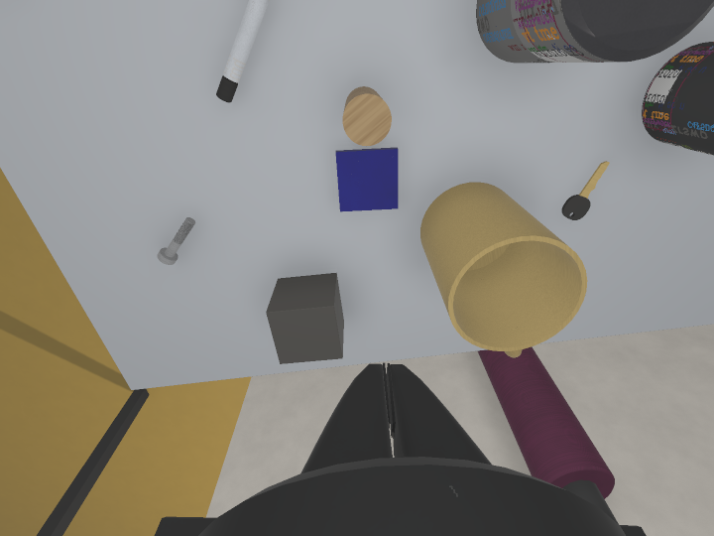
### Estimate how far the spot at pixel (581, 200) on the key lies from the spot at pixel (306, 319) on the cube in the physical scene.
Straight line: 242 mm.

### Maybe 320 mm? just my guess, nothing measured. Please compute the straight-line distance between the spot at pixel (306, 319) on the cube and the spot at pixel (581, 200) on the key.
242 mm or so.

